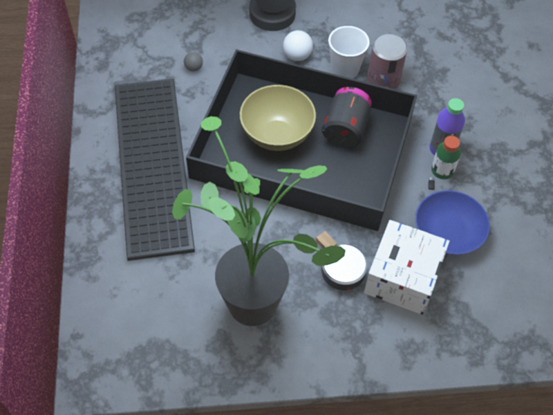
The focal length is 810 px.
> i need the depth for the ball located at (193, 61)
The camera is separated from the ball located at (193, 61) by 1.78 m.
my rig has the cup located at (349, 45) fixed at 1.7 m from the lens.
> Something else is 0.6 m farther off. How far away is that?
Going by the figure you gave, it's 2.3 m.
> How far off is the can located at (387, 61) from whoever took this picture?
The camera is separated from the can located at (387, 61) by 1.6 m.
